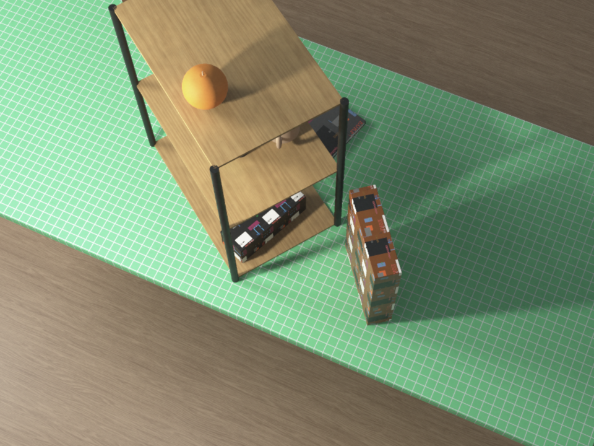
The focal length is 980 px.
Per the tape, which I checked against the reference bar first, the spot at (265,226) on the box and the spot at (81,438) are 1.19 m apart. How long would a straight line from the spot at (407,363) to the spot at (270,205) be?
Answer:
0.48 m.
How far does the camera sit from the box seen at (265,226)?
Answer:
2.23 m.
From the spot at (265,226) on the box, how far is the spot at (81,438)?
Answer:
1.19 m.
